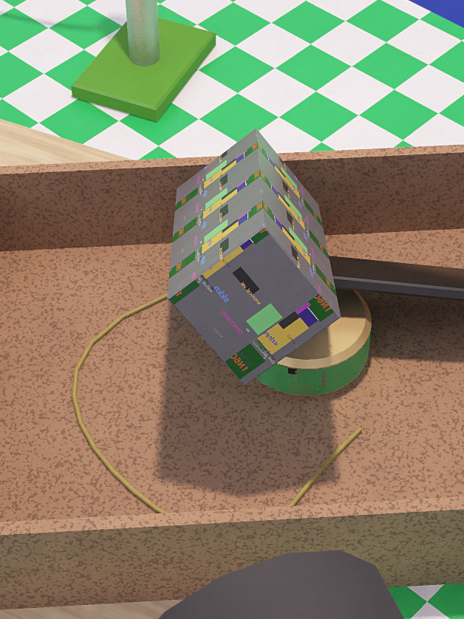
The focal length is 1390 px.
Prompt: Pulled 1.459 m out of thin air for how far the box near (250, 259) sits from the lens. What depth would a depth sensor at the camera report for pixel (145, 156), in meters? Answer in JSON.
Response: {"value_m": 1.064}

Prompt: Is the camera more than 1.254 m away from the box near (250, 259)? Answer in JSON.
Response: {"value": false}

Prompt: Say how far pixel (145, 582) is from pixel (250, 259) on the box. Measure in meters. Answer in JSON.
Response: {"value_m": 0.192}

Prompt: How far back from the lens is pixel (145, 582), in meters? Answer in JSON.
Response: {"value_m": 0.781}

